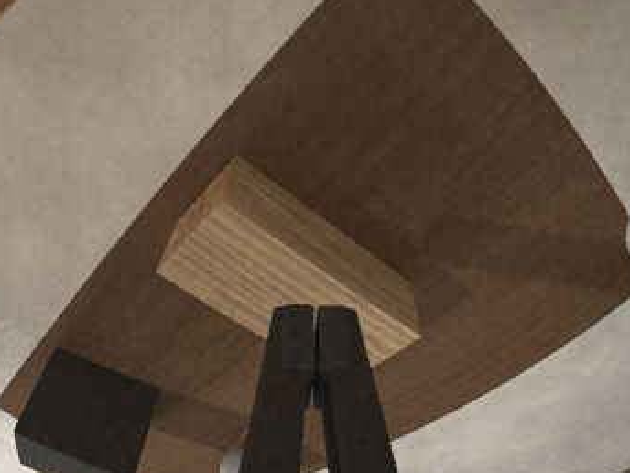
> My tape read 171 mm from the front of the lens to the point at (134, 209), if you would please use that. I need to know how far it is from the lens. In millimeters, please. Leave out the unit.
171
